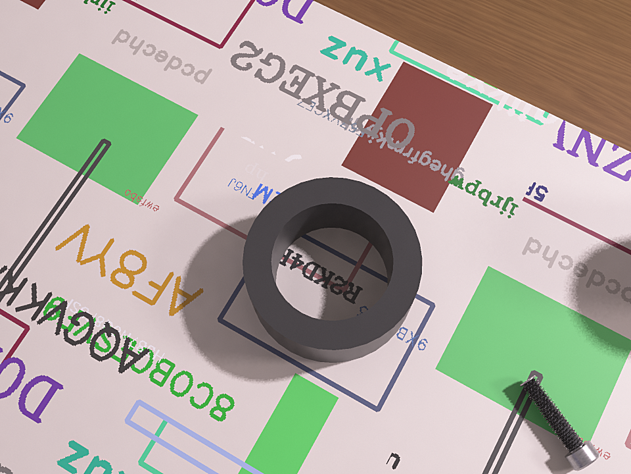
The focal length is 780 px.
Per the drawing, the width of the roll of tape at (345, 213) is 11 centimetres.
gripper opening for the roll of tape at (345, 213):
11 centimetres
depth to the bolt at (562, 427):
48 centimetres
